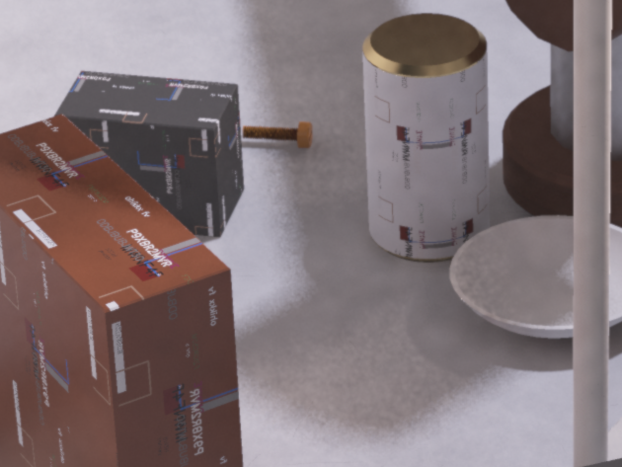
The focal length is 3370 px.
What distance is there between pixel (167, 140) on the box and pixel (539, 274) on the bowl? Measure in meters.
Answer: 0.2 metres.
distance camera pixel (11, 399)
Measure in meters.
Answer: 1.6 metres.
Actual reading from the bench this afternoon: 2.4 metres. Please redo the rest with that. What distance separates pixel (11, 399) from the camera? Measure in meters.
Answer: 2.4 metres.
